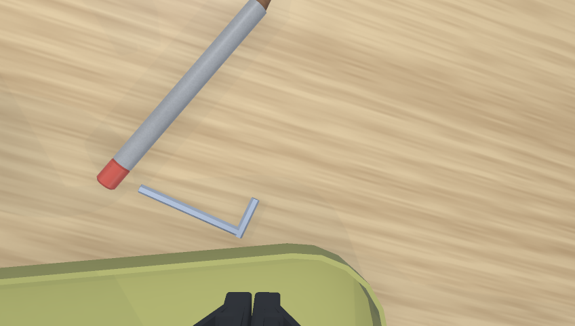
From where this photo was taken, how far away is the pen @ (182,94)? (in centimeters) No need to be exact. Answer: 20 cm
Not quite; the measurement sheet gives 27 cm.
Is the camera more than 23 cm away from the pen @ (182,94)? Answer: yes
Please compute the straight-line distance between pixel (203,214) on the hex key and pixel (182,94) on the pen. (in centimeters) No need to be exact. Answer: 8 cm
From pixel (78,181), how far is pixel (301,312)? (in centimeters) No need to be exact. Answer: 17 cm
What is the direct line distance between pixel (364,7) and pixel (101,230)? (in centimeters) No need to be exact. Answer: 23 cm
